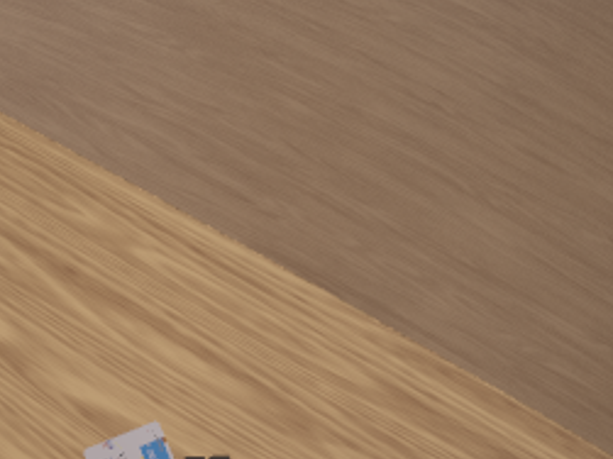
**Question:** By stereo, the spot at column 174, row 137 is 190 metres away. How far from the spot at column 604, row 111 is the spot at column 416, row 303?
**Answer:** 0.86 metres.

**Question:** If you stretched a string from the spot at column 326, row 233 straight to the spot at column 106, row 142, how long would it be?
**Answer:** 0.56 metres.

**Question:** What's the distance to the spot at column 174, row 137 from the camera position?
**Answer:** About 1.43 metres, going by the photo. Is 190 metres a typo?

